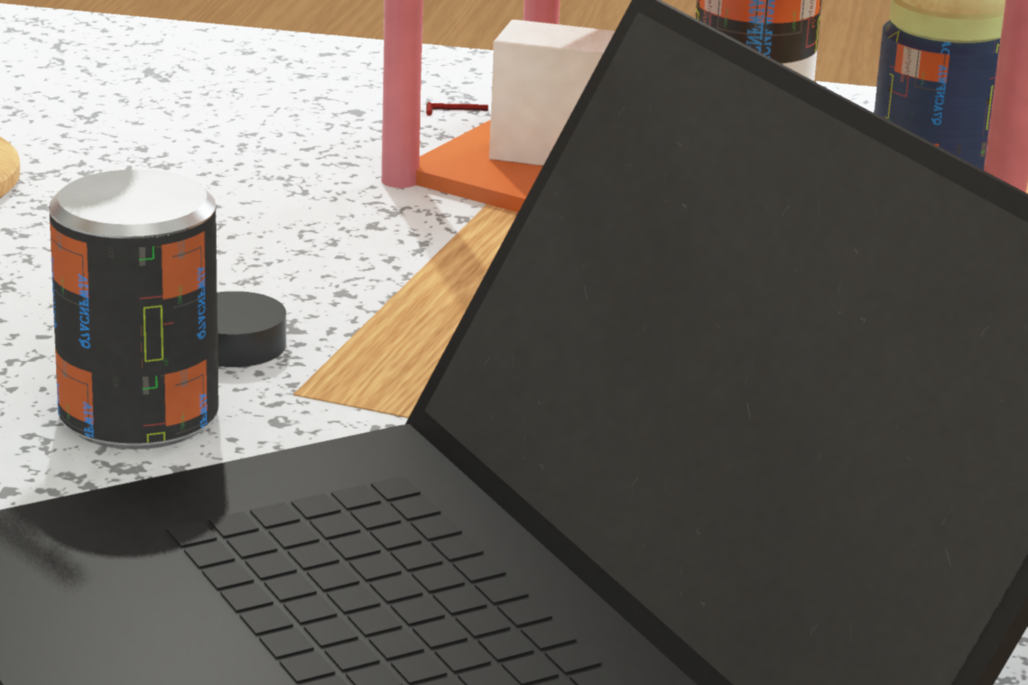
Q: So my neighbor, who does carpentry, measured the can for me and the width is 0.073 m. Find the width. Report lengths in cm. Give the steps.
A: Physical span ≈ 7.3 cm (as stated)
Answer: 7.3 cm
